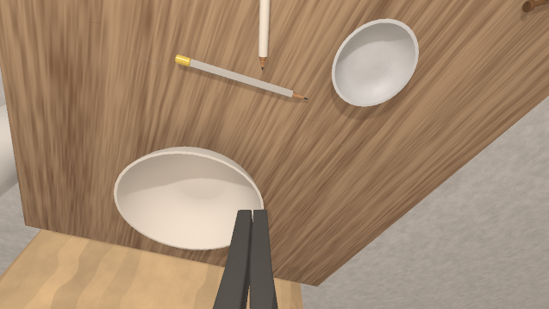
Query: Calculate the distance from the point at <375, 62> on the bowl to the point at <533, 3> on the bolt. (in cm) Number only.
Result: 13.6
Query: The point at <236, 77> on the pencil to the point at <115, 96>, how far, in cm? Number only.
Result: 13.1
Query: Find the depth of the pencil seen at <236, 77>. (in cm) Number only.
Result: 24
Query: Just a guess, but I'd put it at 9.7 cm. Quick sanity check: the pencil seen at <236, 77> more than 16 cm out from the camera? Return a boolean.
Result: true
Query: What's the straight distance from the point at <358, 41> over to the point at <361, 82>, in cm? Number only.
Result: 4.1
